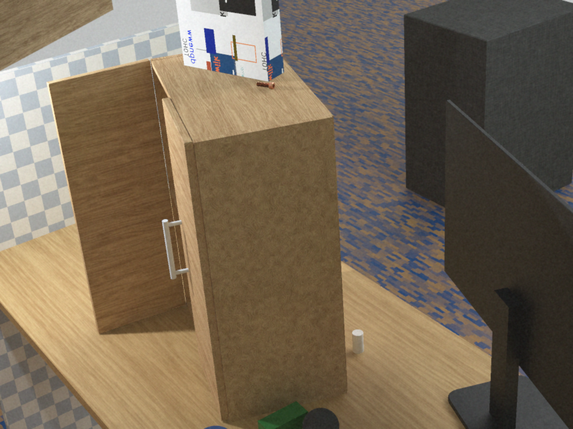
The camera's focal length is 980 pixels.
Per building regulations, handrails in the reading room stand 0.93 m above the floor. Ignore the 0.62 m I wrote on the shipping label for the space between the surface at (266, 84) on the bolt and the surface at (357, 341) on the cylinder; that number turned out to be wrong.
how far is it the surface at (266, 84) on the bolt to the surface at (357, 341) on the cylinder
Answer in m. 0.57
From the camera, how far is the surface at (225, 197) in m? 1.61
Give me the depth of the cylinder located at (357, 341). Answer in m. 1.97
